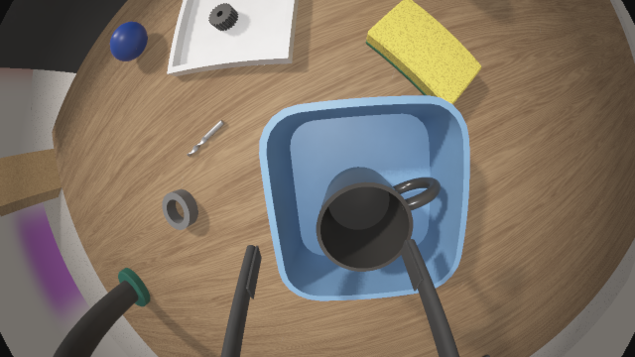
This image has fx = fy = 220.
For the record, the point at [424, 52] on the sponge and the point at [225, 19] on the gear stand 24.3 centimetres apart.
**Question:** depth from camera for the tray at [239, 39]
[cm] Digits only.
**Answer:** 23.5

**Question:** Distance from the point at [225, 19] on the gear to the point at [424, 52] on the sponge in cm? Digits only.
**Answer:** 24.3

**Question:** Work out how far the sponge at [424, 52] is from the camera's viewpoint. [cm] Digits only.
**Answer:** 19

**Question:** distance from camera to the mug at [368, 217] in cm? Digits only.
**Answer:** 25.4

